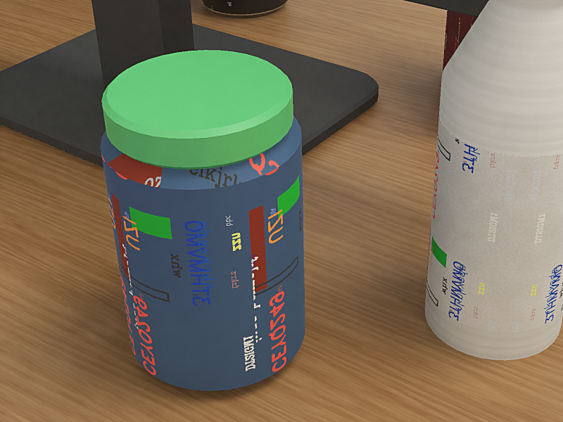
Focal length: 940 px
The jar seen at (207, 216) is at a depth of 32 cm.
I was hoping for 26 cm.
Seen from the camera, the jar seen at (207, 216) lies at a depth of 32 cm.
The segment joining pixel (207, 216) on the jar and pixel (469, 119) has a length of 9.9 cm.
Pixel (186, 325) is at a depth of 34.8 cm.
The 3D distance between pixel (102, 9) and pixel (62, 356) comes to 23.2 cm.
